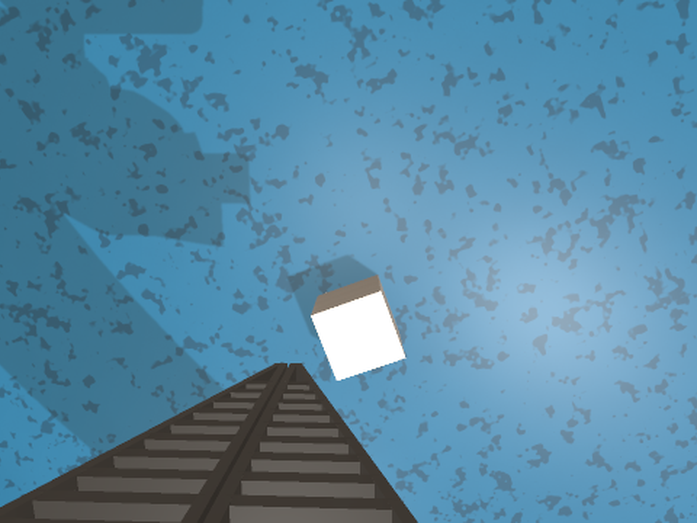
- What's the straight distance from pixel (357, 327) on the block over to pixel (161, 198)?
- 10.5 cm
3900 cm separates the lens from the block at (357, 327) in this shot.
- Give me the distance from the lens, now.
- Roughly 17.5 cm. The 3900 cm figure must have the wrong number or unit.
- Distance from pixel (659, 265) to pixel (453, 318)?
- 9.4 cm
